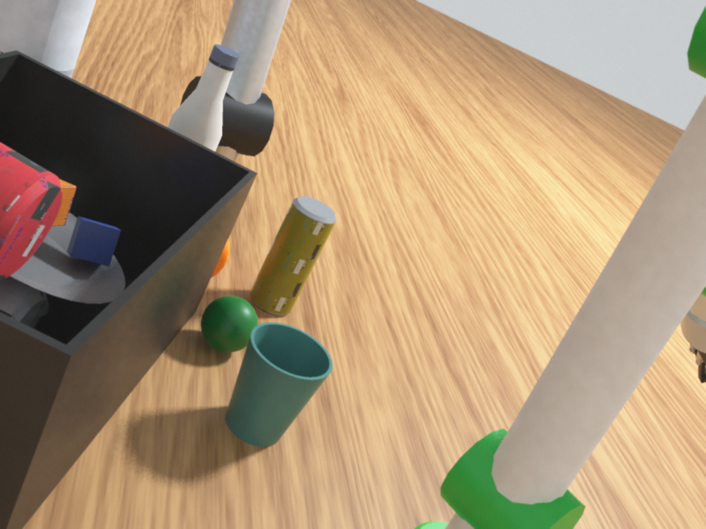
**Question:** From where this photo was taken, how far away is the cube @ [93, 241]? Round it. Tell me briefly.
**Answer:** The distance between the lens and the cube @ [93, 241] is 26 in.

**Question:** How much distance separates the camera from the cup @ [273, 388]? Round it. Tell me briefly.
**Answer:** Relative to the camera, the cup @ [273, 388] sits at a depth of 26 in.

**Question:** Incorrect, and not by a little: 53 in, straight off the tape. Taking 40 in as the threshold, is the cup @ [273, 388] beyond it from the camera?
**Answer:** yes

